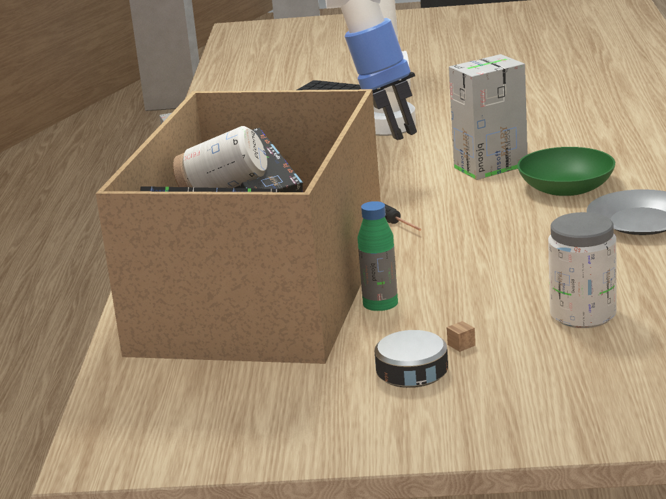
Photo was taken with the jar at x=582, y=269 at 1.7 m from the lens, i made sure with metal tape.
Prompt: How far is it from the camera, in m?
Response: According to the information above, 1.7 m.

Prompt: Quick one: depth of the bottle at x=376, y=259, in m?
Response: 1.8 m from the camera.

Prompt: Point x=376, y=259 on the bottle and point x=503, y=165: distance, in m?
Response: 0.49 m

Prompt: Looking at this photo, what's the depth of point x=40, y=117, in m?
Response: 5.19 m.

